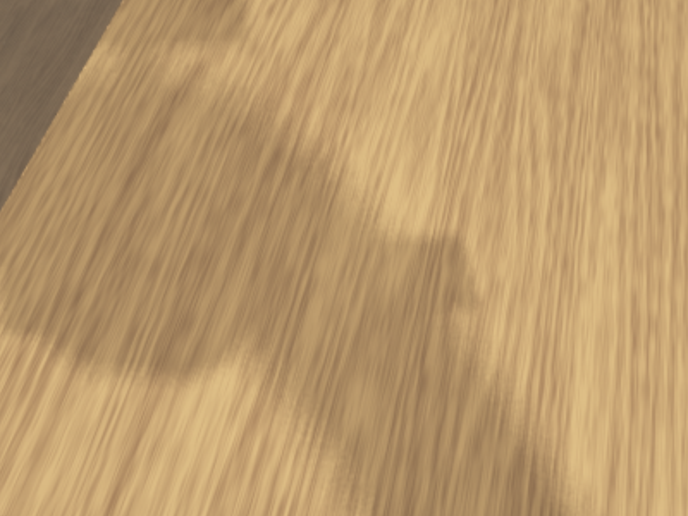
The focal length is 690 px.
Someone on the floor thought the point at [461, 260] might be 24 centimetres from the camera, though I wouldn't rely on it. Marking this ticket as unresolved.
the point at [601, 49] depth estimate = 38.4 centimetres
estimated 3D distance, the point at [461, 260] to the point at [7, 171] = 97.3 centimetres
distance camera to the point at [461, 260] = 31.2 centimetres
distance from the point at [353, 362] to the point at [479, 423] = 5.7 centimetres
